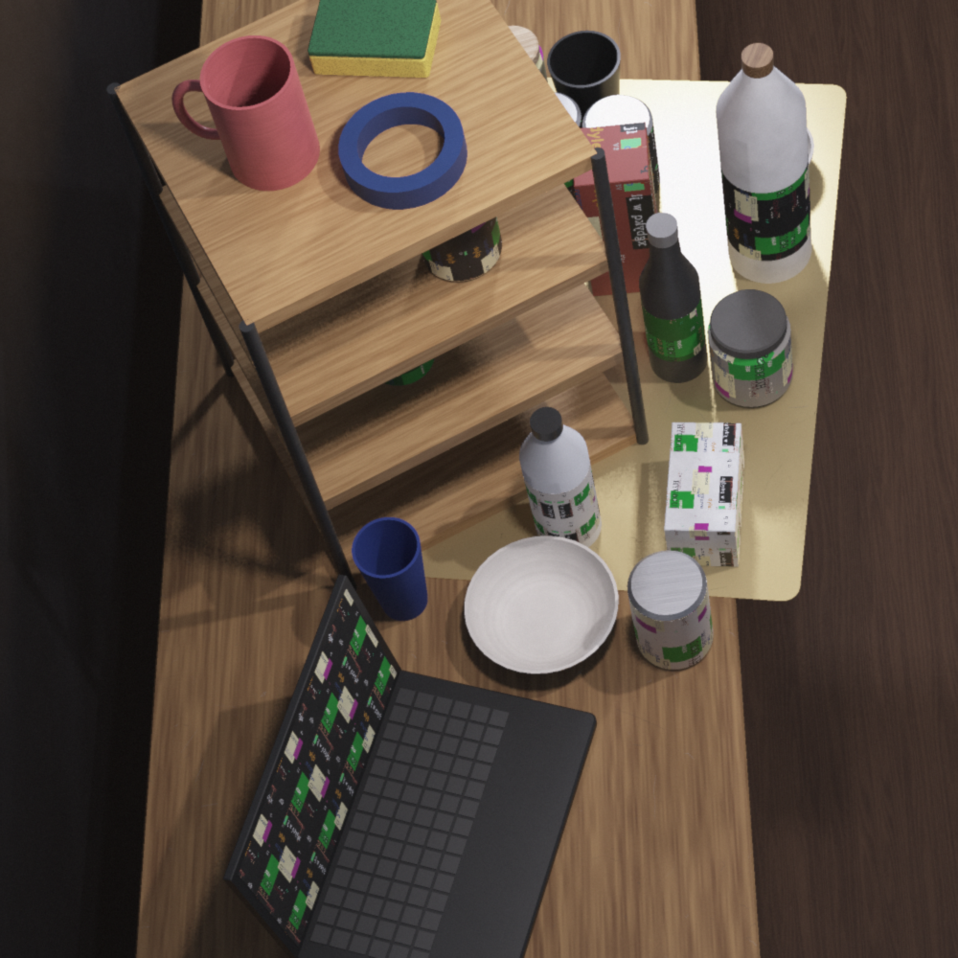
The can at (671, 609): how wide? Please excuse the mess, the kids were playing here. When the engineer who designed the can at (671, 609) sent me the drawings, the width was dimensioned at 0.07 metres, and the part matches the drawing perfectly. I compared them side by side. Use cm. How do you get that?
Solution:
True size = 7.0 cm (as stated)
There's nothing to calculate: the width is 7.0 cm.
